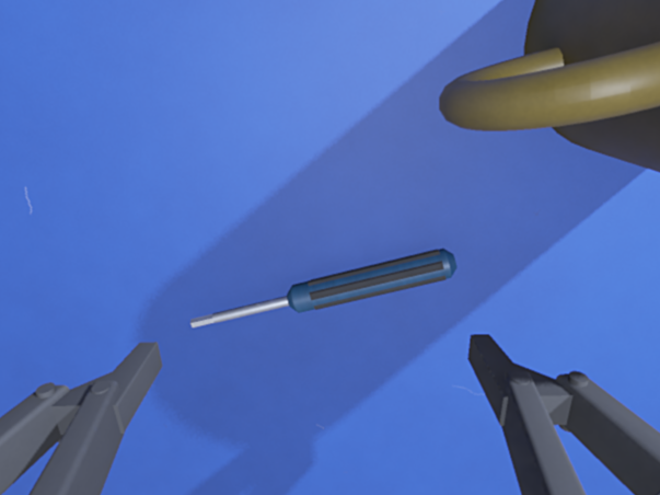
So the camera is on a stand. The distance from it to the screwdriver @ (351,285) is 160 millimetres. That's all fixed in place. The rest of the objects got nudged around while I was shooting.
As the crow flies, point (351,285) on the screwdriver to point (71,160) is 115 millimetres.
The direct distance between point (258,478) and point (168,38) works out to 203 millimetres.
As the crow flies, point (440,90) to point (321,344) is 111 millimetres.
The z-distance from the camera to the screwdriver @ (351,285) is 160 millimetres.
